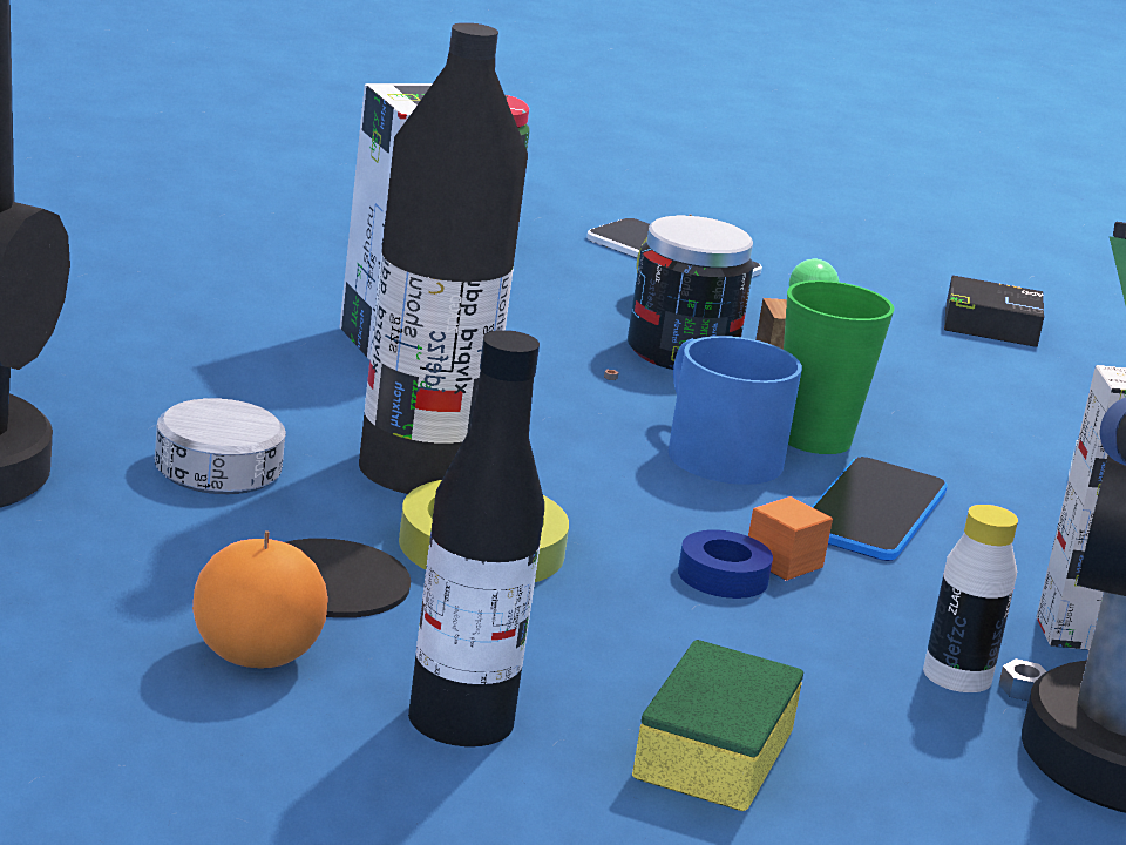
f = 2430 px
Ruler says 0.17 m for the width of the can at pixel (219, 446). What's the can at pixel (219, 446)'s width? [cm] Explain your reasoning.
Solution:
Physical span: about 17.0 cm (given)
Answer: 17.0 cm
